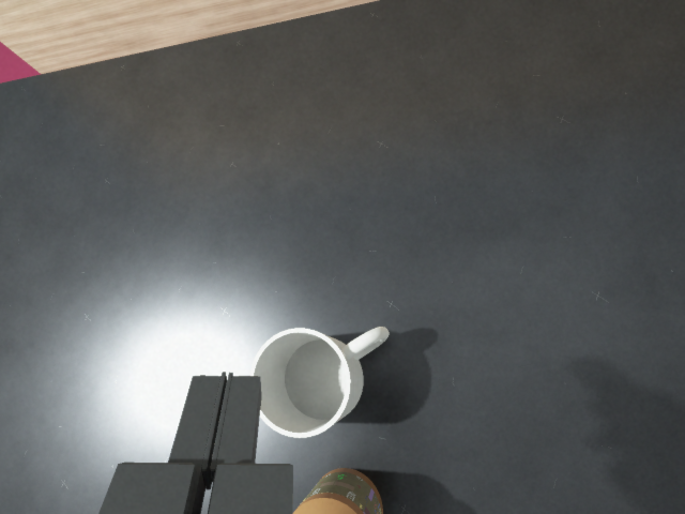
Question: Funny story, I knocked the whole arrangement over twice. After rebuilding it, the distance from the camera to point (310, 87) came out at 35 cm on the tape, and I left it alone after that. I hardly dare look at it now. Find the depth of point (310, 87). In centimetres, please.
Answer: That's 35 cm.

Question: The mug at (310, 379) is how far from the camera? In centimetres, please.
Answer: 28.2 cm from the camera.

